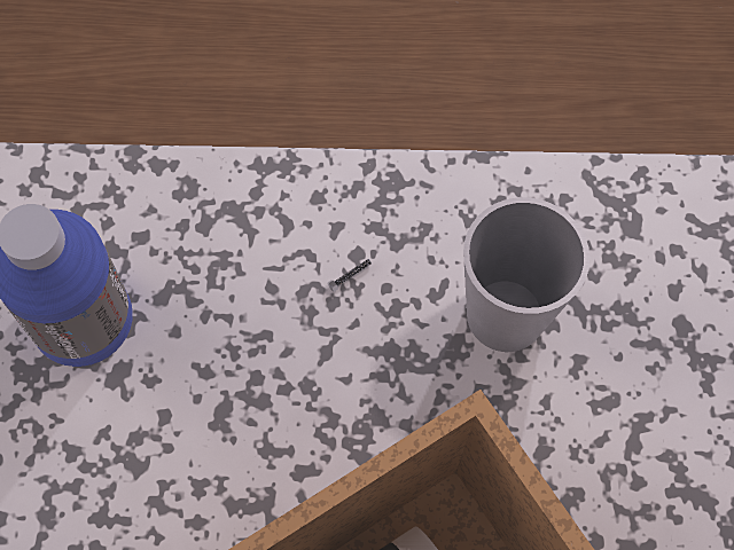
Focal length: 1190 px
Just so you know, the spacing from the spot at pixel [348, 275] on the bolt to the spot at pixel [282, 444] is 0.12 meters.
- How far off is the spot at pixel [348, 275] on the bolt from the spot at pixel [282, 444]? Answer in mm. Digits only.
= 120
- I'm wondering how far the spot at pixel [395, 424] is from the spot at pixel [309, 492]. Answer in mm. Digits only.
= 69
